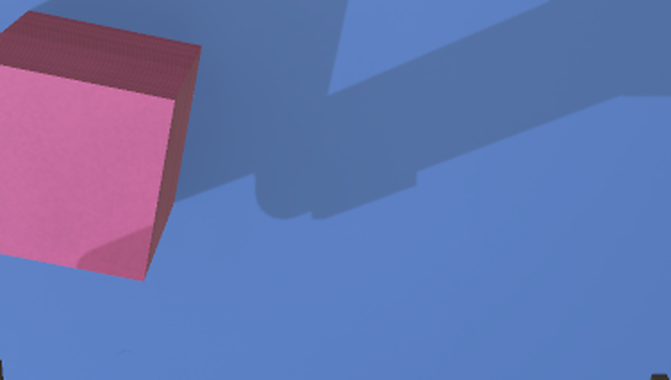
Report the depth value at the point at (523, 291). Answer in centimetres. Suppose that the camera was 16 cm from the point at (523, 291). 16
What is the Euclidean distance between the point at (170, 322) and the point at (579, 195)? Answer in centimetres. 6.3
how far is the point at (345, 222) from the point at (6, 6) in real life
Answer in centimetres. 5.6
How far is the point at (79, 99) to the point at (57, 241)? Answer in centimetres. 1.9
